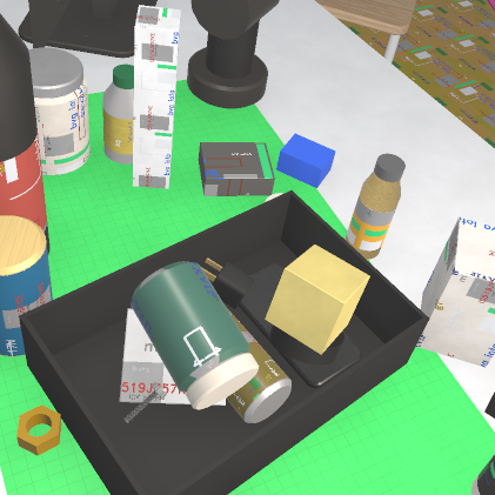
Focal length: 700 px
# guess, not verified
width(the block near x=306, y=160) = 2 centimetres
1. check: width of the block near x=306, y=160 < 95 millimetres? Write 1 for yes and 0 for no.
1
